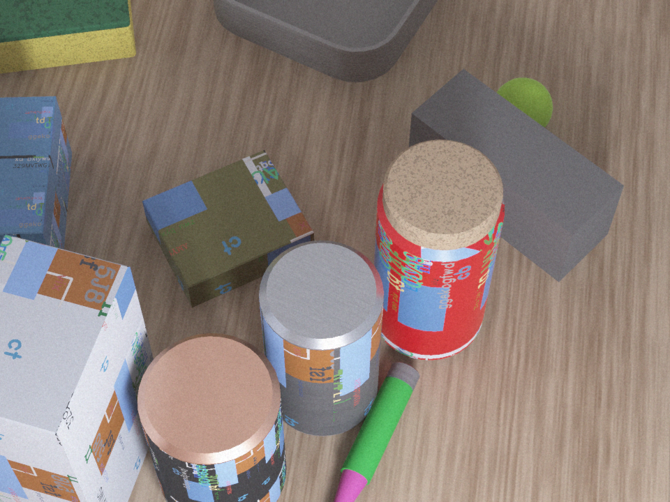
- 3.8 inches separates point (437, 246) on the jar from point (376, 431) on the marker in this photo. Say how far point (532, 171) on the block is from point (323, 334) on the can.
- 5.9 inches.
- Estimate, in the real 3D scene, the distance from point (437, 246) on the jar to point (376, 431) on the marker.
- 3.8 inches.
